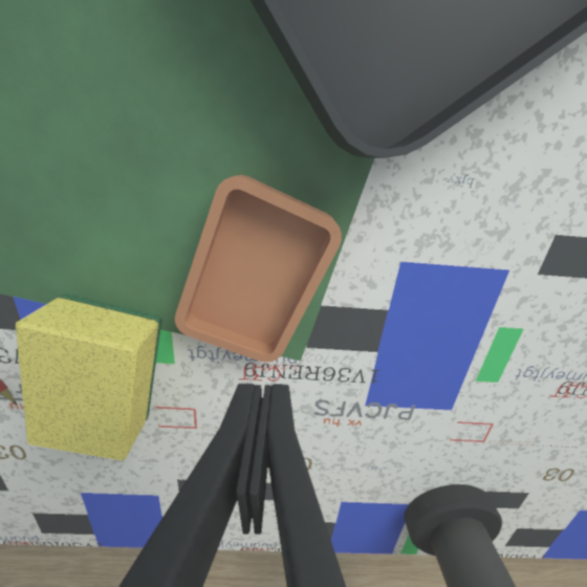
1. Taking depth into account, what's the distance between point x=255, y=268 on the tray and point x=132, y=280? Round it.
3 inches
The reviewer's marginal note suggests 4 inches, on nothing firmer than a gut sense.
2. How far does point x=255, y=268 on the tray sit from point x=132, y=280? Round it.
3 inches
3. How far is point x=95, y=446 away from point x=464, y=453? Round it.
12 inches
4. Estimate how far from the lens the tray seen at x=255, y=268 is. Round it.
7 inches
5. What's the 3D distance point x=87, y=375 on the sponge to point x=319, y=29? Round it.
9 inches
